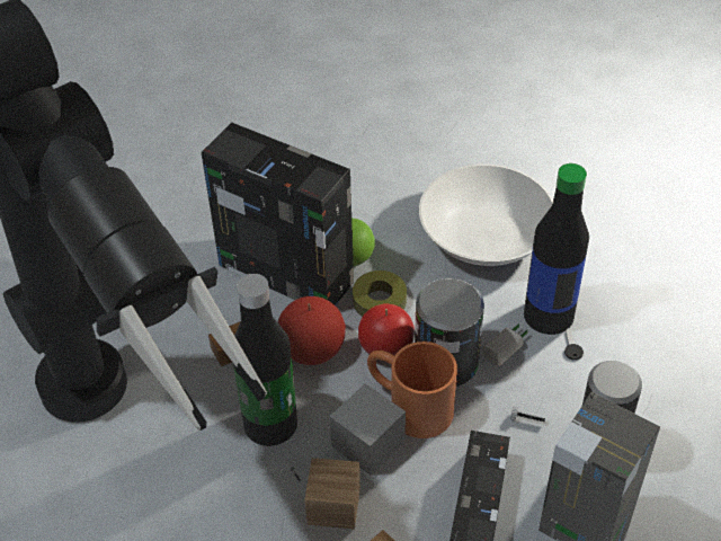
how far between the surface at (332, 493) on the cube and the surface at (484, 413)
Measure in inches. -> Approx. 8.5 inches.
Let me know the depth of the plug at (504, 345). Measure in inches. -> Approx. 51.3 inches.
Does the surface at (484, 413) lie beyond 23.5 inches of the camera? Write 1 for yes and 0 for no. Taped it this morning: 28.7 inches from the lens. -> 1
